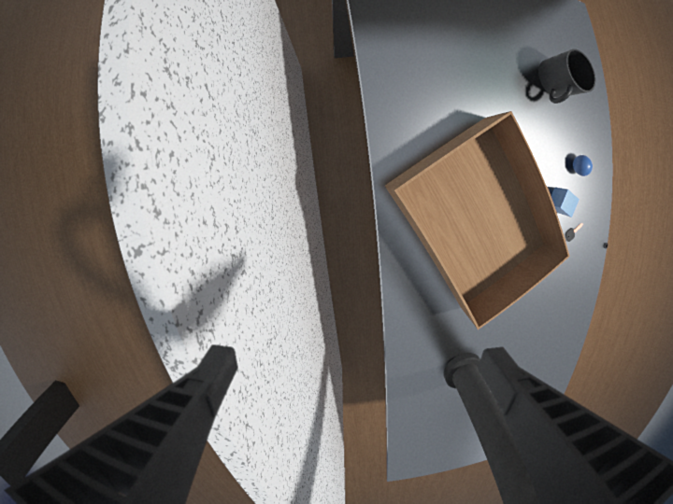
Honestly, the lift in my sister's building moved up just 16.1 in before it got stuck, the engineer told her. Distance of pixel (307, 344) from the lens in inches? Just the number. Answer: 18.8
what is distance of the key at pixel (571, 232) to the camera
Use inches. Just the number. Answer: 17.8
